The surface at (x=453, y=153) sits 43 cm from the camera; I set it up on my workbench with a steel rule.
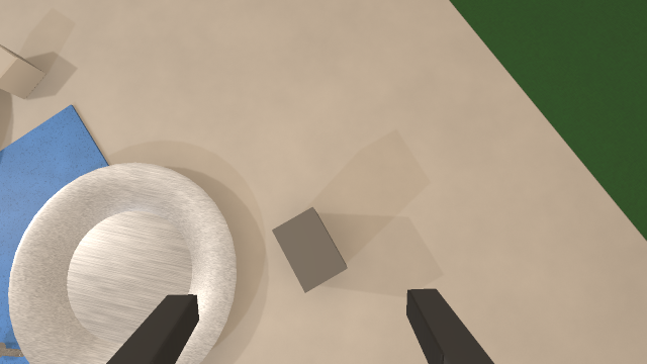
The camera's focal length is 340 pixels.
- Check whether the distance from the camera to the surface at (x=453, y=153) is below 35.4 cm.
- No.
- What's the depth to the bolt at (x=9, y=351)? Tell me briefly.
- 39.6 cm.
